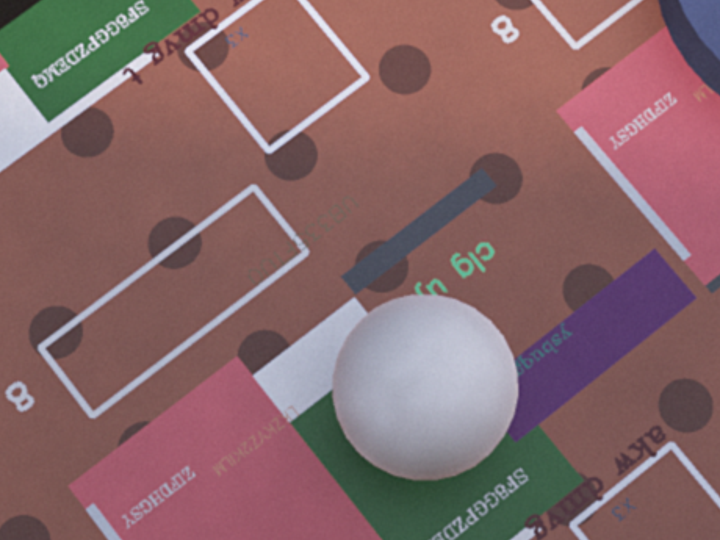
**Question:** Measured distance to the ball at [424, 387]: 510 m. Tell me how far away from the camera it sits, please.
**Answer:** That 510 m doesn't fit this picture. I'd estimate 508 mm.

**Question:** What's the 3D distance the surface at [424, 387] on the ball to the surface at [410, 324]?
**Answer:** Roughly 20 mm.

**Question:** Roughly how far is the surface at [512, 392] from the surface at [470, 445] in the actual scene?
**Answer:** Roughly 22 mm.

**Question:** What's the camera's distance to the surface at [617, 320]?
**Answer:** Roughly 570 mm.

